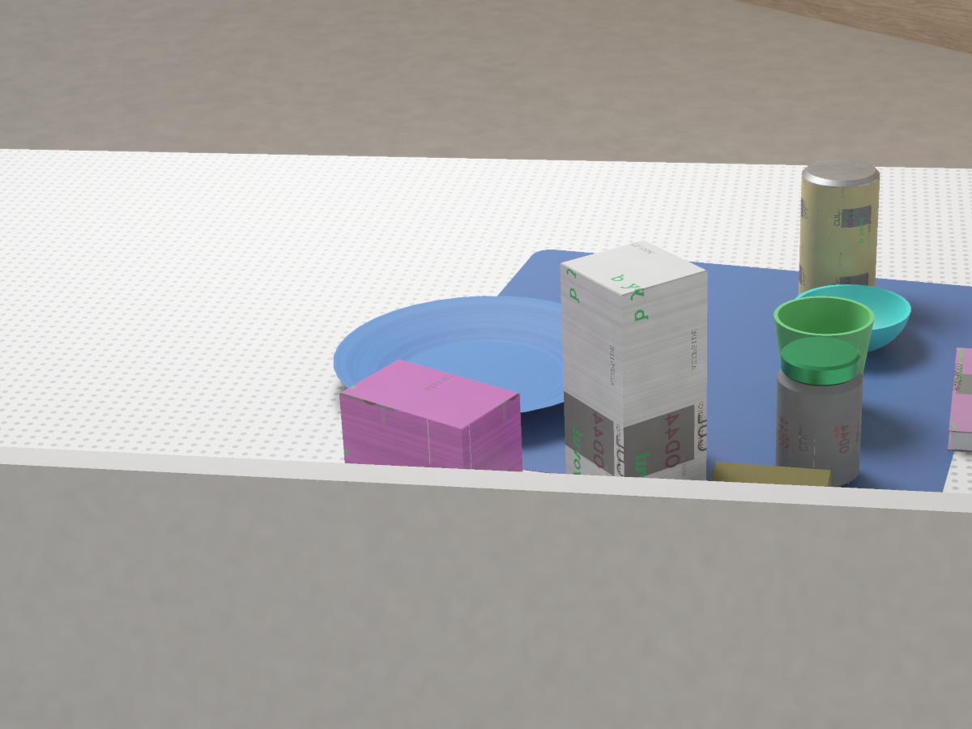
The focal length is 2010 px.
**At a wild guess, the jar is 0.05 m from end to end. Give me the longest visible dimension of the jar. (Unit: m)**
0.09

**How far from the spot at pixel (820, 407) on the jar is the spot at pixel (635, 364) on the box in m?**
0.16

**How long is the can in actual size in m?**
0.11

